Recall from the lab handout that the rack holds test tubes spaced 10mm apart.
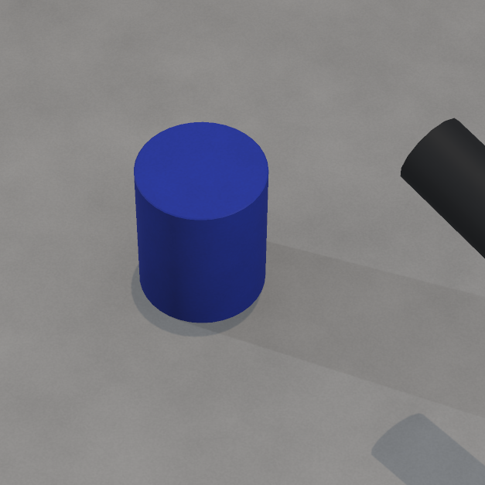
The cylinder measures 41mm across.
